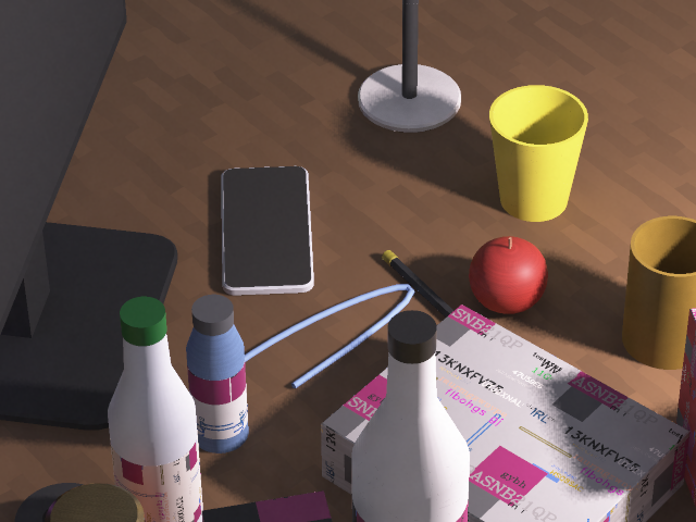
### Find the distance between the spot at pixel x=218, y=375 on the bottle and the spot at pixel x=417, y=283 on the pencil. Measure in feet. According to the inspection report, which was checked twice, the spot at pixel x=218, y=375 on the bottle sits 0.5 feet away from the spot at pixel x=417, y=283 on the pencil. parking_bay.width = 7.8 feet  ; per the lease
0.5

